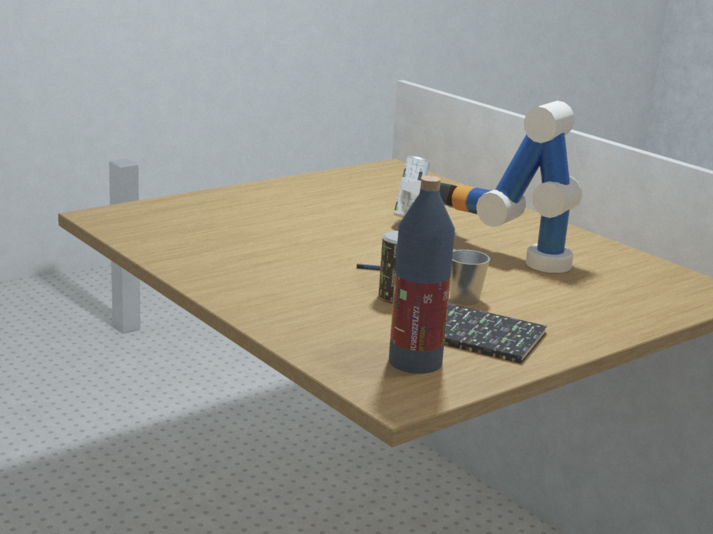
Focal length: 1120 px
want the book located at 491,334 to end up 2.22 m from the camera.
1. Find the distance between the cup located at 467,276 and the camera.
Approximately 2.03 m.
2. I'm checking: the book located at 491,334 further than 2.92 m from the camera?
Nope.
